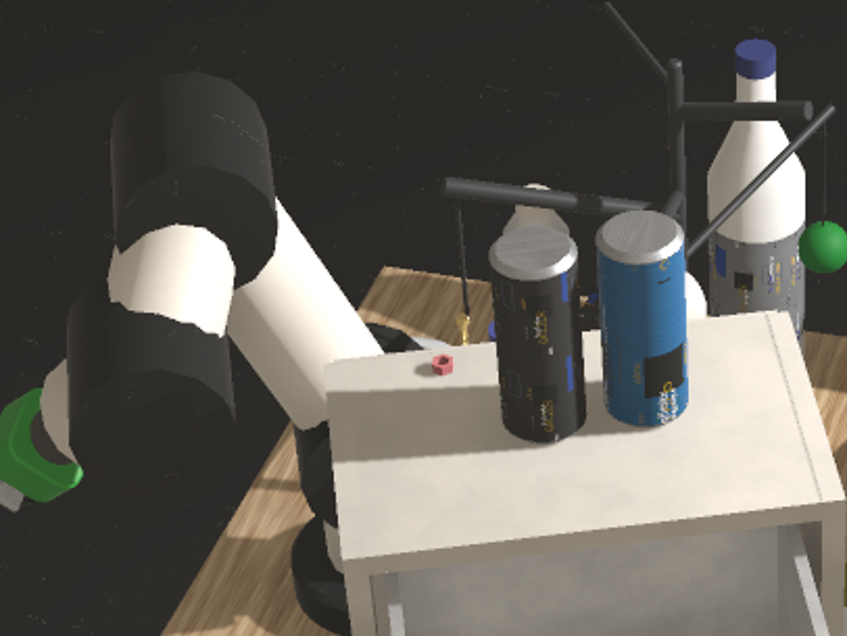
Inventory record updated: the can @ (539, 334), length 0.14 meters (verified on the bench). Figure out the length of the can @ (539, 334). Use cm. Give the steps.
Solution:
Real size ≈ 14.0 cm (from the question)
There's nothing to calculate: the length is 14.0 cm.
